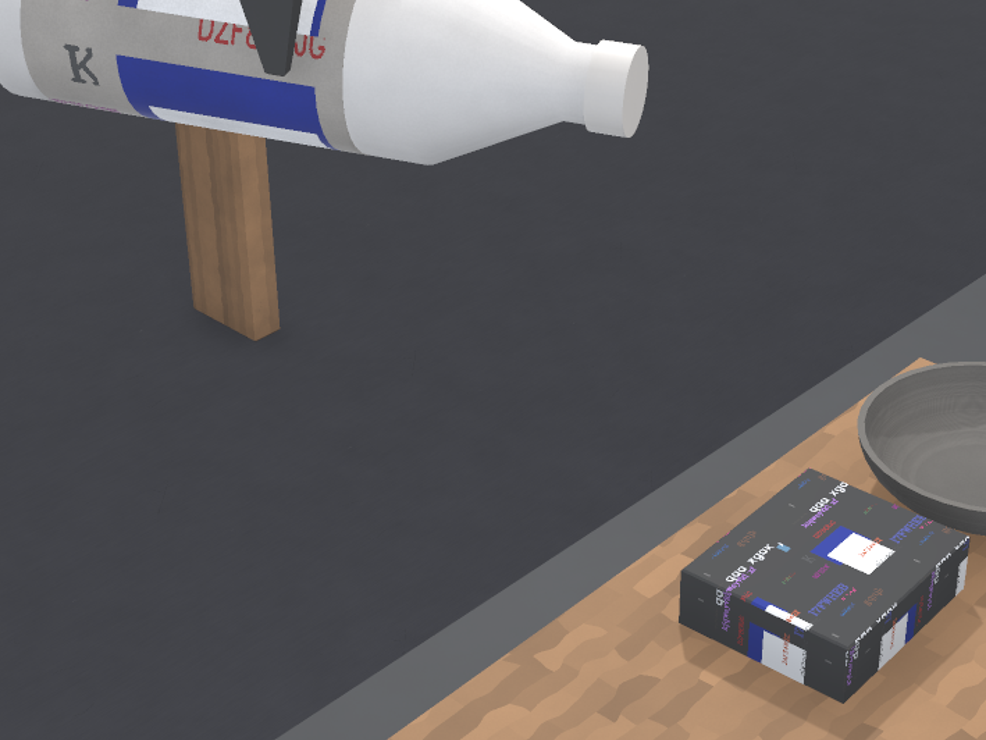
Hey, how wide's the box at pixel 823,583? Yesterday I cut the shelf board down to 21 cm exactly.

8.1 cm.

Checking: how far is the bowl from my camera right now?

90.8 cm.

